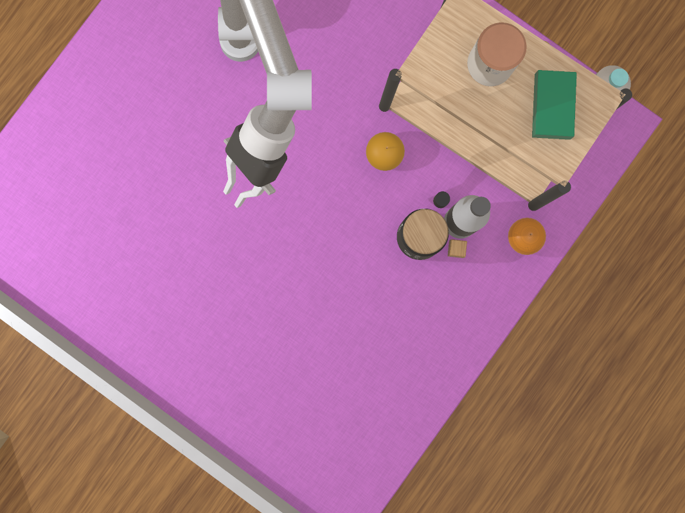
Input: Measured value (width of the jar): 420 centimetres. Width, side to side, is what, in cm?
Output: It looks closer to 9 centimetres, so I'd double-check that 420 centimetres.
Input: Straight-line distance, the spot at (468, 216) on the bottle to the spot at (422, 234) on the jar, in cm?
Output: 10 centimetres
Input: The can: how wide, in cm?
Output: 7 centimetres
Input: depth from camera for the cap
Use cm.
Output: 196 centimetres
